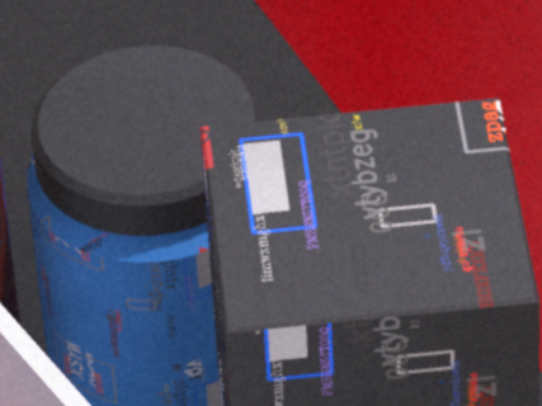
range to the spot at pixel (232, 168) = 948 mm.
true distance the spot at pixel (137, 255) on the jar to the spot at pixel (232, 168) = 97 mm.
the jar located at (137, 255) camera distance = 1039 mm.
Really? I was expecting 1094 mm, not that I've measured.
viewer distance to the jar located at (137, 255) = 1039 mm.
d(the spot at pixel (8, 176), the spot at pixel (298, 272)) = 321 mm.
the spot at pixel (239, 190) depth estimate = 942 mm.
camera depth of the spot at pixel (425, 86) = 2215 mm.
